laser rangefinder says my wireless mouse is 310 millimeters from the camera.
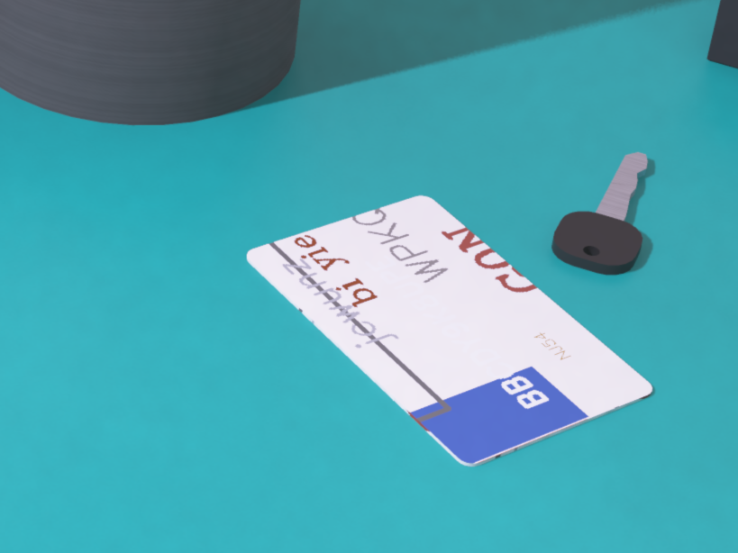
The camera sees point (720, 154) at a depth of 603 millimeters.
